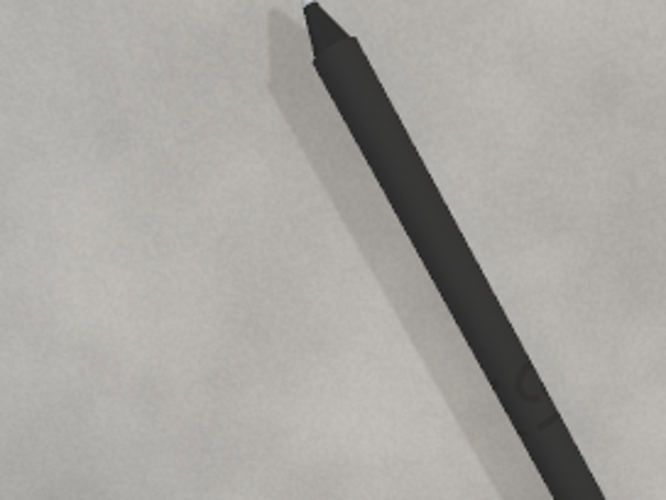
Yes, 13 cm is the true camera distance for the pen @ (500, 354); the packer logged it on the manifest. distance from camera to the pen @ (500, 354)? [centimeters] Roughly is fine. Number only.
13
